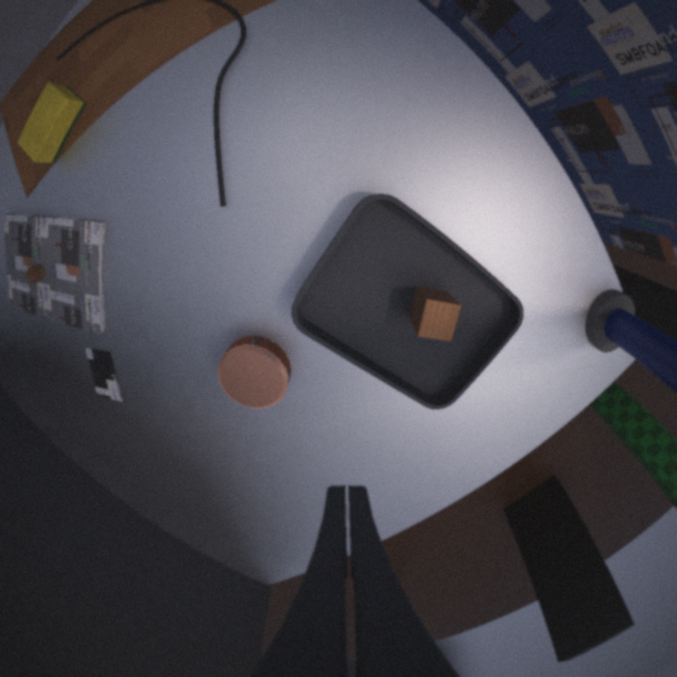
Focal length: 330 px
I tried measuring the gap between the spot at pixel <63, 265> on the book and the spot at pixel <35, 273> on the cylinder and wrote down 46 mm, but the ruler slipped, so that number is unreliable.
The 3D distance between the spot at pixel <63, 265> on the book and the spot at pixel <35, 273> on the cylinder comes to 49 mm.
